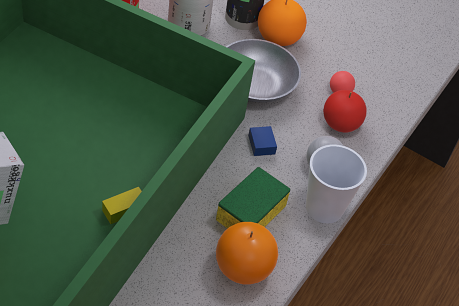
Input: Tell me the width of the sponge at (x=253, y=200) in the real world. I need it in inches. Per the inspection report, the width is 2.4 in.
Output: 2.4 in
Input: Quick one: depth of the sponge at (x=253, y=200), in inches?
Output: approximately 41.9 in
